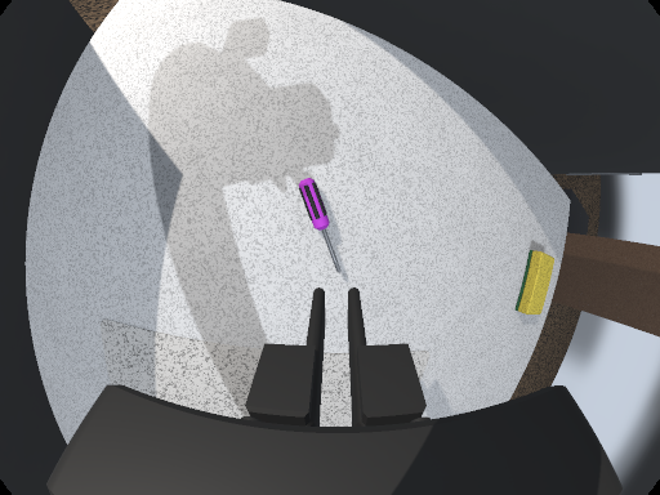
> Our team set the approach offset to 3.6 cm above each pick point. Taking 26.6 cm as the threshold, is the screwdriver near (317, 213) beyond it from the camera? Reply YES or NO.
NO
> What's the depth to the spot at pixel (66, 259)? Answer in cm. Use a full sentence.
Along the camera's viewing axis, the spot at pixel (66, 259) is 14.1 cm out.
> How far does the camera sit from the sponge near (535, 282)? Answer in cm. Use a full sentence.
The depth of the sponge near (535, 282) is 29 cm.
